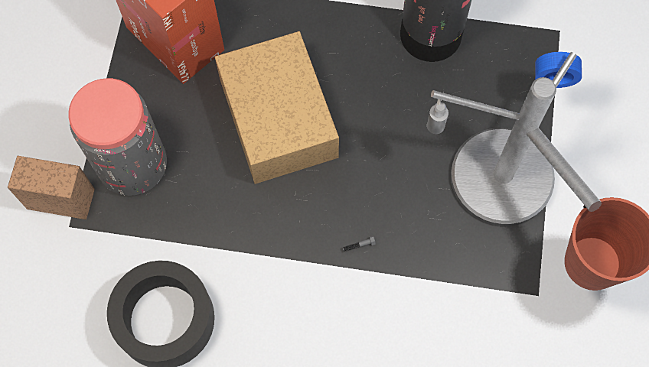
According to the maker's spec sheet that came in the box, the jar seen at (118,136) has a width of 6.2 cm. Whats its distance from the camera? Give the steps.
True size ≈ 6.2 cm, as given
Endpoints: (84, 153), (151, 120)
Apparent size = sqrt((151 - 84)^2 + (153 - 120)^2) = 75 px
Focal length ≈ 990 px
Distance from the camera = focal length * true size / apparent size = 990 * 6.2 / 75 = 81.8 cm
